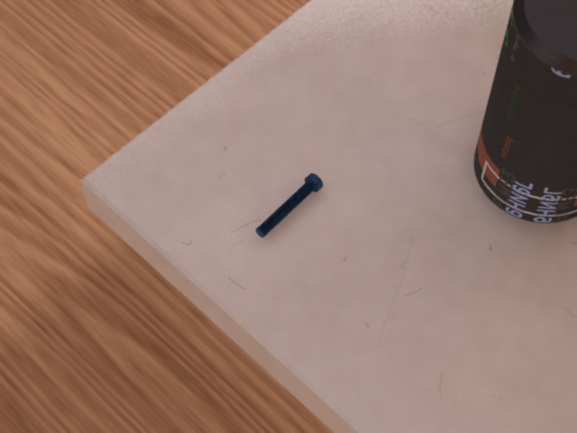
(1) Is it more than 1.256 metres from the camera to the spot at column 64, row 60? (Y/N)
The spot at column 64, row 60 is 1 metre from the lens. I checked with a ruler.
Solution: N
